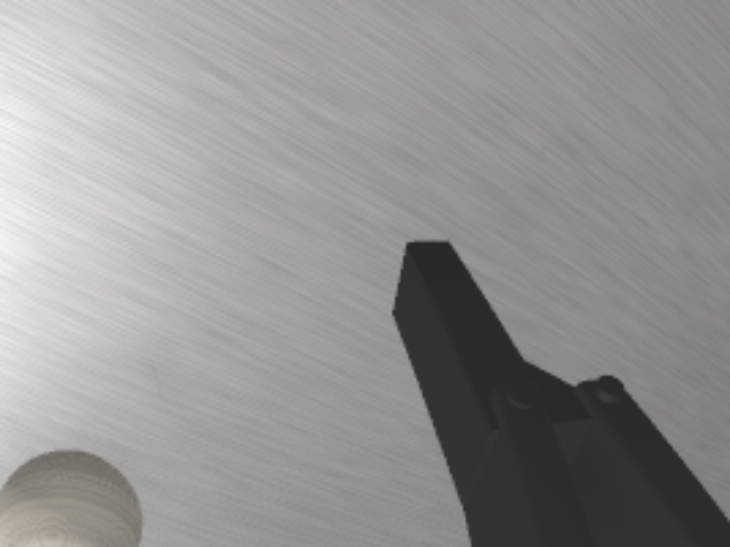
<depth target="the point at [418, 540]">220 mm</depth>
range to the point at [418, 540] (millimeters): 220
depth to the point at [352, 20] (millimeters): 131
